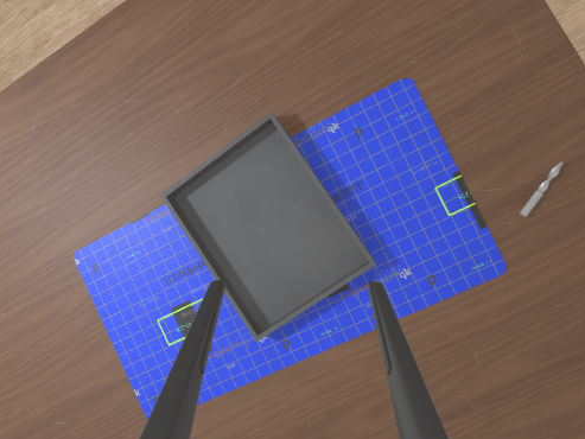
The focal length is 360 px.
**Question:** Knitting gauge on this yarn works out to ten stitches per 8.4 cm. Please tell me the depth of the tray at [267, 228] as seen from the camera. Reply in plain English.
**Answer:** Estimated at 42.8 cm.

